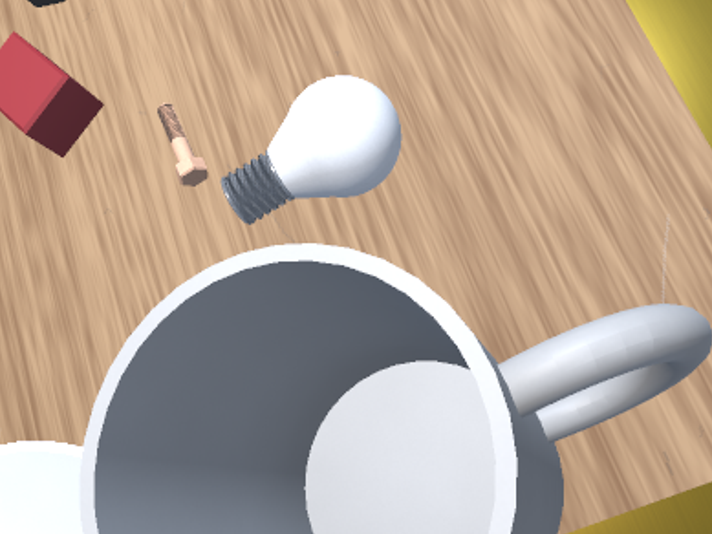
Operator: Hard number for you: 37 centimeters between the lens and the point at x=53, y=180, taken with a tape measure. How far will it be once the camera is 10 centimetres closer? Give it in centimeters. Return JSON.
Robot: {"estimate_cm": 27}
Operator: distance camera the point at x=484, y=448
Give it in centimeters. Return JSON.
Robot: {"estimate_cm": 26.3}
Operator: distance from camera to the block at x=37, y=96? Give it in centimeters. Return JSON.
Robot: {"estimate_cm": 34.9}
